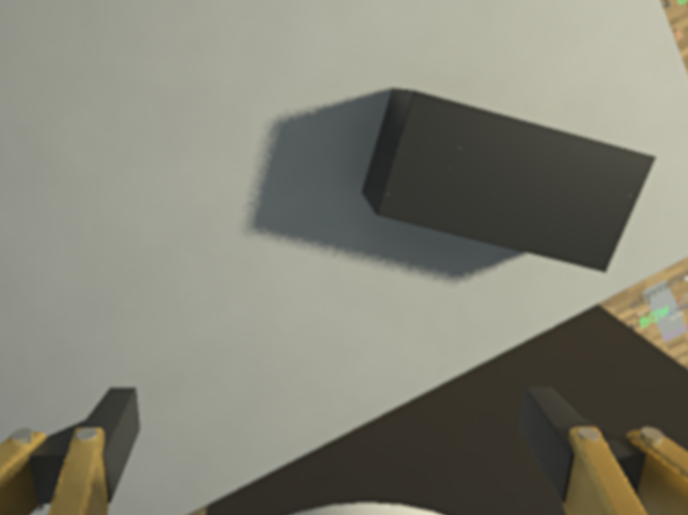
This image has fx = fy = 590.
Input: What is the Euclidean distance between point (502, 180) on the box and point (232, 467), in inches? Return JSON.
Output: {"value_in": 15.2}
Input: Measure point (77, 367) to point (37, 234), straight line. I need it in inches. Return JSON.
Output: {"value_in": 5.3}
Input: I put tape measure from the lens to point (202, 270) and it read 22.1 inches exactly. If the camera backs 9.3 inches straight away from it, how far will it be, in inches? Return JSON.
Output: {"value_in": 31.4}
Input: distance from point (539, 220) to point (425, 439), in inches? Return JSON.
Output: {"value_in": 29.5}
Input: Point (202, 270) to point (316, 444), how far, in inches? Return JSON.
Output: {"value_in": 8.9}
